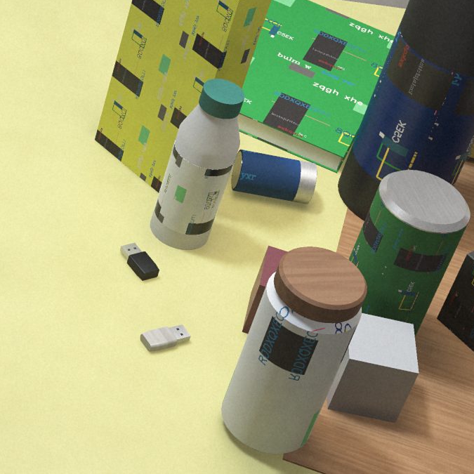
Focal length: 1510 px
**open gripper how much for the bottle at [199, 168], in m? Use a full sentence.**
Measured across, the bottle at [199, 168] comes to 0.045 m.

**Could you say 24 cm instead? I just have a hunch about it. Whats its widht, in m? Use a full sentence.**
The true width of the bottle at [199, 168] is 0.045 m.

